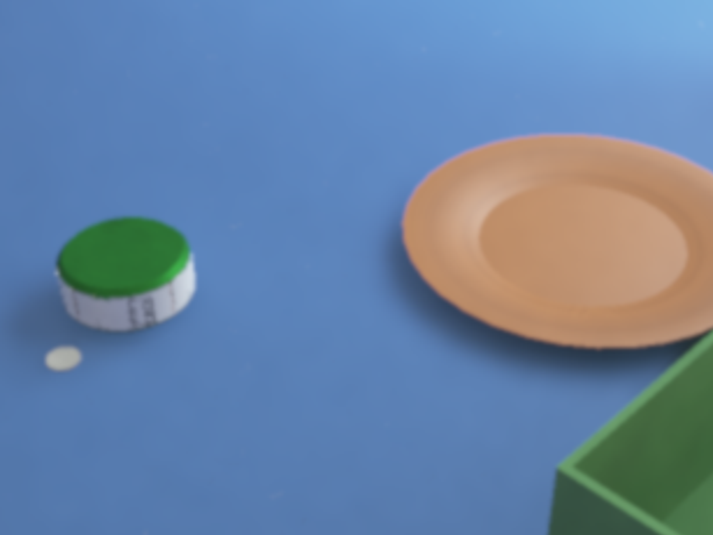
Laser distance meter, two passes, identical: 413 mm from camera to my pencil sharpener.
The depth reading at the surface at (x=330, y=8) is 1127 mm.
